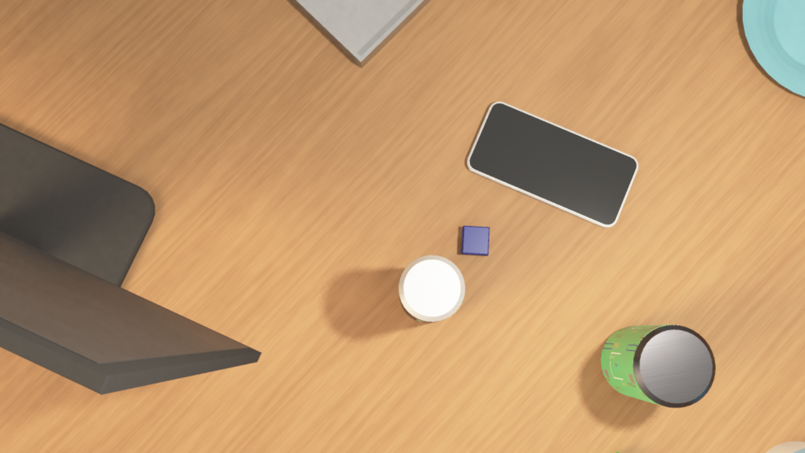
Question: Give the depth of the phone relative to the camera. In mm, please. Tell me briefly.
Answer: Looks like 817mm.

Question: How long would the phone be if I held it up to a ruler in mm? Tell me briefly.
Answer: Roughly 153mm at its longest.

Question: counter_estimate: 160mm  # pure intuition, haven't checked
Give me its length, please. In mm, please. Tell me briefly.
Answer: It comes to about 153mm.

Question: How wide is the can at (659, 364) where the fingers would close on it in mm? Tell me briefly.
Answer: Approximately 64mm.

